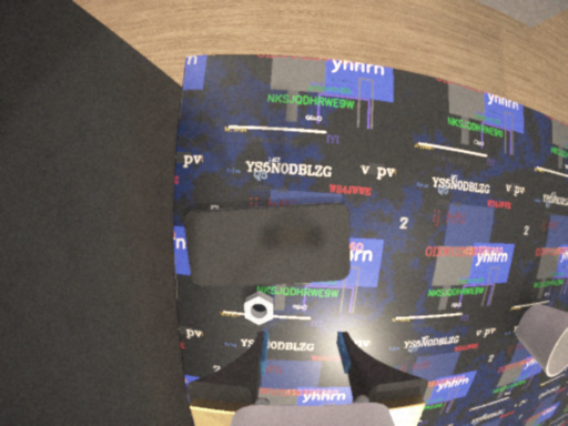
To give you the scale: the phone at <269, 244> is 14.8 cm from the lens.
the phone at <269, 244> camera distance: 14.8 cm.
